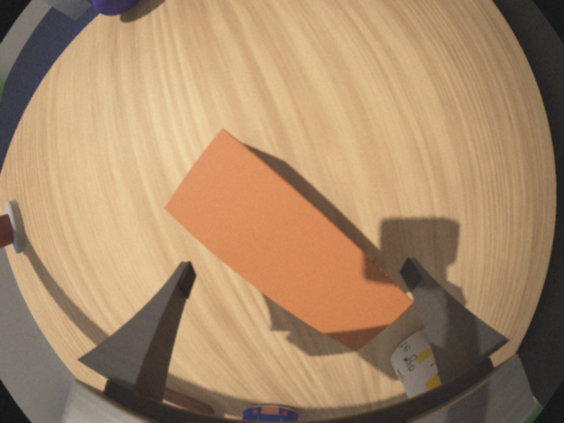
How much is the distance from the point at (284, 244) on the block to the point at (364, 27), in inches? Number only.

6.1

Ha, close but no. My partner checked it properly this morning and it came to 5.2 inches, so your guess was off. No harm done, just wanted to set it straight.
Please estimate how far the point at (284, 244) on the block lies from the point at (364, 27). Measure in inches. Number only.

5.2

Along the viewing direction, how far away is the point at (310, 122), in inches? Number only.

3.6

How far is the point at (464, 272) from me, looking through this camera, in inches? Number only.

4.1

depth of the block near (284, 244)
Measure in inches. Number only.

2.7

